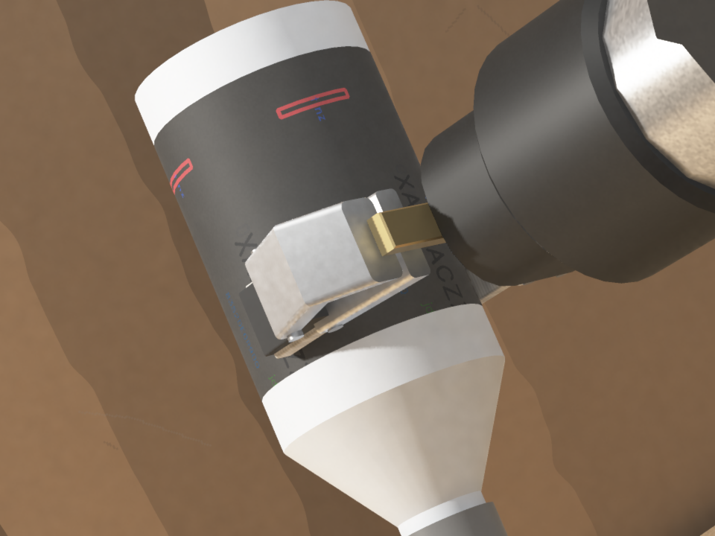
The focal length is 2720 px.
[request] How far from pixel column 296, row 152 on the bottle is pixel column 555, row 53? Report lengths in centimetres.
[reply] 10.9
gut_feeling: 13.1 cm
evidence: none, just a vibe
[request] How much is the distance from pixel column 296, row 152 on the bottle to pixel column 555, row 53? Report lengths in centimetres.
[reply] 10.9
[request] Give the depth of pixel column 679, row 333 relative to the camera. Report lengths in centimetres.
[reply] 100.1
